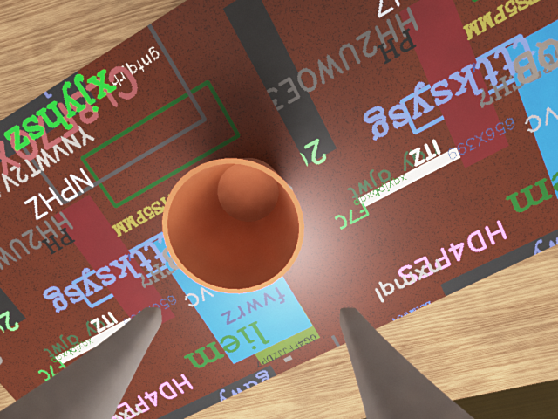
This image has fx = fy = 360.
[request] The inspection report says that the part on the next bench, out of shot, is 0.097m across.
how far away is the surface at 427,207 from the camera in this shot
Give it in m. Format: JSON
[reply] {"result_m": 0.319}
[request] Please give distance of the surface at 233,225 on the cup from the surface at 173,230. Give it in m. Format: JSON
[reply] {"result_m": 0.086}
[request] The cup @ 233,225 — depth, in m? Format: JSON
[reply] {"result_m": 0.305}
